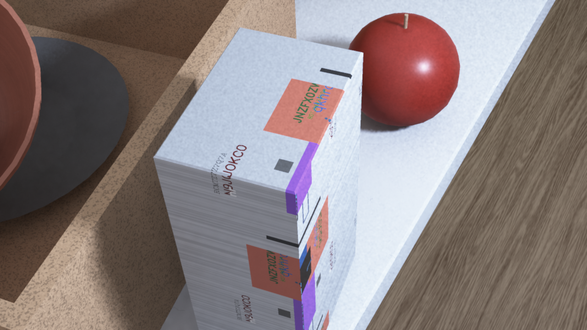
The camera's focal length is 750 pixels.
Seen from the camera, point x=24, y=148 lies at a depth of 40cm.
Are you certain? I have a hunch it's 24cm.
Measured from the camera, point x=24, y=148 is 40cm away.
